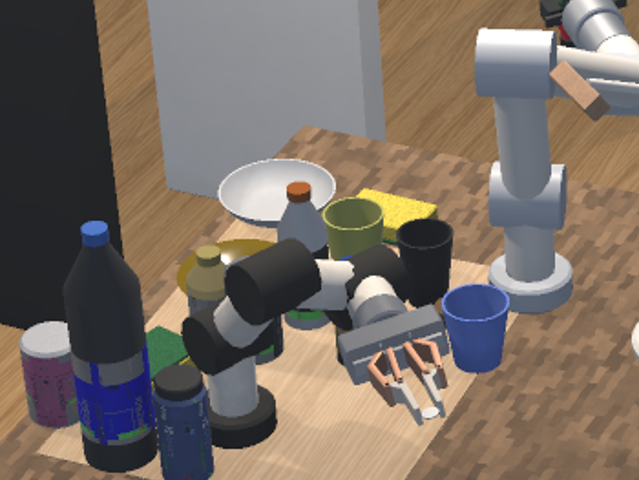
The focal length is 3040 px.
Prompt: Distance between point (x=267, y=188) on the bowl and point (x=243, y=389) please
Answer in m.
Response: 0.55 meters

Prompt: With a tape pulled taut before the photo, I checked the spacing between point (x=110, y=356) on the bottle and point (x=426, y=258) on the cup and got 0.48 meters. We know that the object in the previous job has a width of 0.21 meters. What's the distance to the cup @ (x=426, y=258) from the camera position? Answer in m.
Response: 3.75 meters

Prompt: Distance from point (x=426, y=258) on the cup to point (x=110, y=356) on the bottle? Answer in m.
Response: 0.48 meters

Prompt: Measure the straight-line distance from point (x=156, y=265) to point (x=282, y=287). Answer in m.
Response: 1.97 meters

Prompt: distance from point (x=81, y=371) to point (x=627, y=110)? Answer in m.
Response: 0.83 meters

